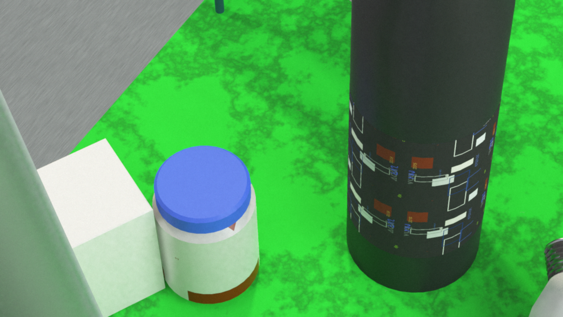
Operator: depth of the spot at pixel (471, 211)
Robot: The scene depth at the spot at pixel (471, 211) is 35.1 inches.
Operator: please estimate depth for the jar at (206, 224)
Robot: The jar at (206, 224) sits 34.1 inches from the camera.
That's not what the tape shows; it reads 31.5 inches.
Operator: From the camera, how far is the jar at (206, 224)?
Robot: Seen from the camera, the jar at (206, 224) lies at a depth of 31.5 inches.
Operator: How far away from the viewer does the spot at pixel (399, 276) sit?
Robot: The range from the camera to the spot at pixel (399, 276) is 33.7 inches.
